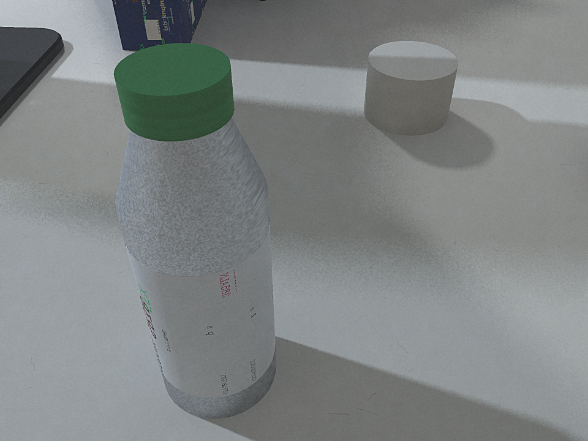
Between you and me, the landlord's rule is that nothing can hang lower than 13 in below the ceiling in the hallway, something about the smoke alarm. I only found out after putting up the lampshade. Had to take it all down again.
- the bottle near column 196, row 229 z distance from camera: 6 in
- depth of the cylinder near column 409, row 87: 14 in
